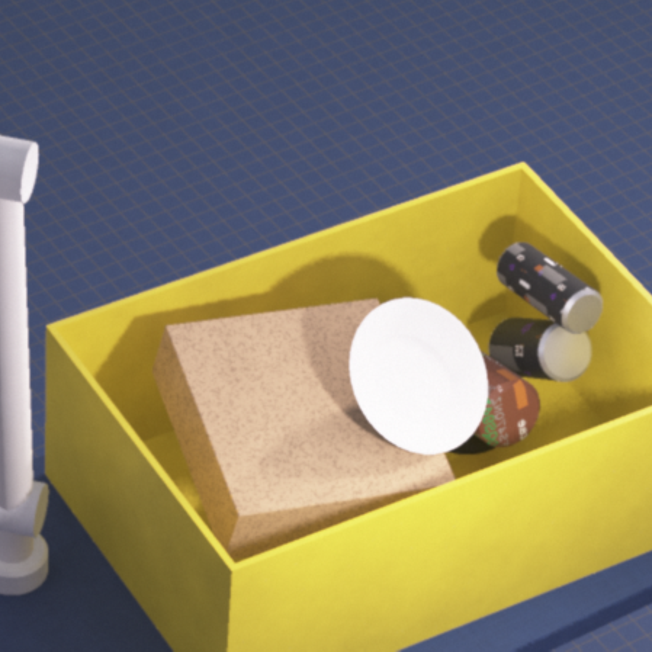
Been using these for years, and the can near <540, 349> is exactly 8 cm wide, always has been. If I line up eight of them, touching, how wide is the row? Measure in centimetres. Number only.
64

